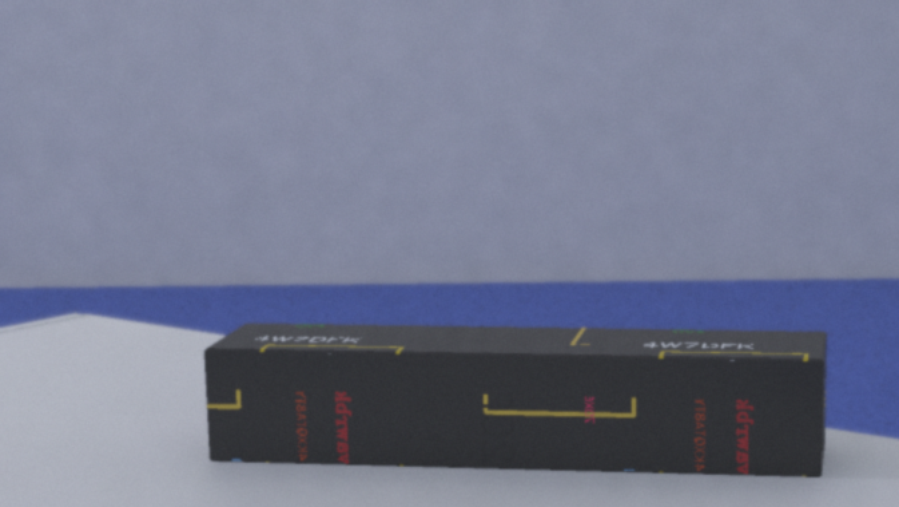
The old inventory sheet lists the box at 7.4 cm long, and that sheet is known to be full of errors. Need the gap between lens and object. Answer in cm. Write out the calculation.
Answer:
Real span ≈ 20.6 cm
Opposite edges: (205, 395), (825, 404)
Apparent span = √((825 − 205)² + (404 − 395)²) = 620 px
Focal length ≈ 2040 px
Depth = focal length × real span / apparent span = 2040 × 20.6 / 620 = 67.8 cm
